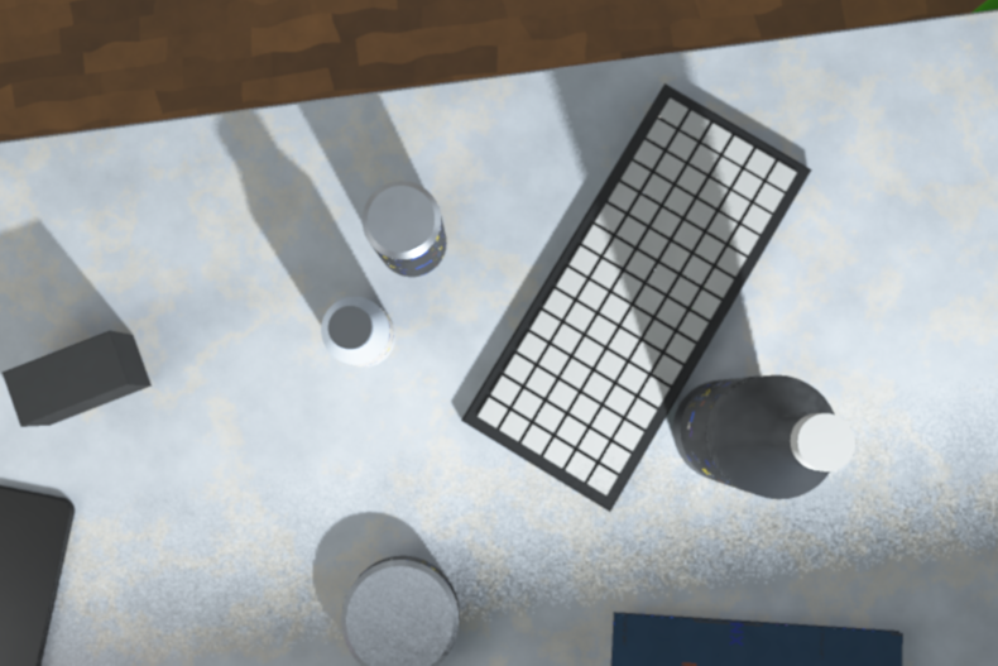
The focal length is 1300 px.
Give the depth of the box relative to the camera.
92.8 centimeters.
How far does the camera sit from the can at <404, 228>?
Looks like 86.7 centimeters.
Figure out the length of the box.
I make the box about 9.4 centimeters.
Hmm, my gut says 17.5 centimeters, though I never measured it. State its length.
9.4 centimeters.
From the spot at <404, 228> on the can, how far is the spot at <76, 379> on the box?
Looks like 26.7 centimeters.
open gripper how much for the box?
The box: about 4.7 centimeters.
